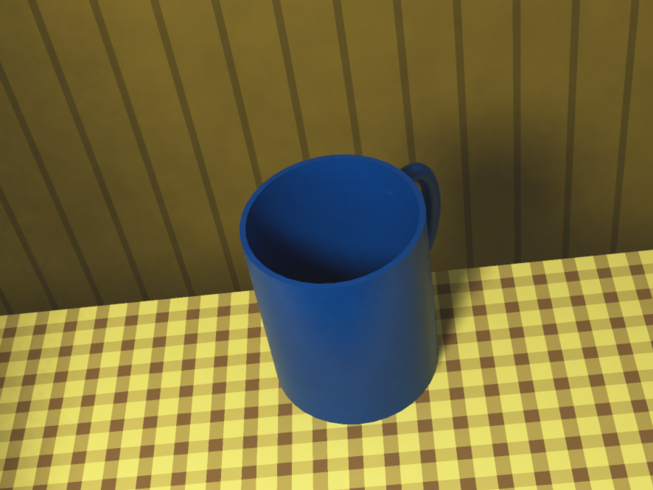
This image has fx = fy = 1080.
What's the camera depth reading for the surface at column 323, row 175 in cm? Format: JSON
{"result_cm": 56.4}
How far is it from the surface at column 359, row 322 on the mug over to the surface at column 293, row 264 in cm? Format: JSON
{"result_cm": 9.3}
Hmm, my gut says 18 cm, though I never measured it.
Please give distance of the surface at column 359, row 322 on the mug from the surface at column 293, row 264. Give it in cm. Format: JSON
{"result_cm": 9.3}
